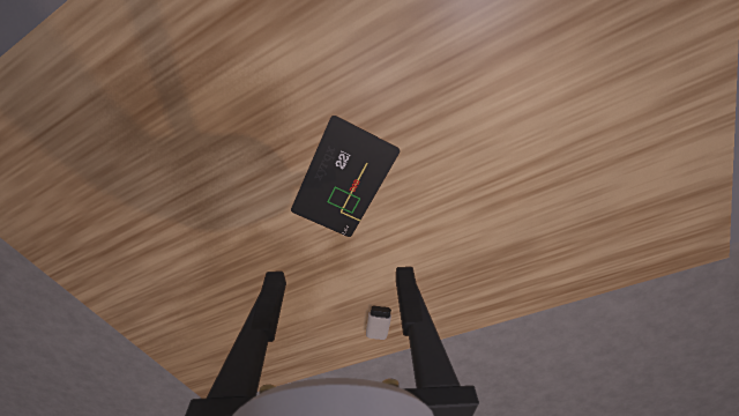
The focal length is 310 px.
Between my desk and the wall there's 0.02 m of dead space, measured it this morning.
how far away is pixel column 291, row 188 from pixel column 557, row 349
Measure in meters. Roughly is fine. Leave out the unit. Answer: 1.77
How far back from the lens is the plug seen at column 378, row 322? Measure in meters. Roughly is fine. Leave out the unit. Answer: 0.29
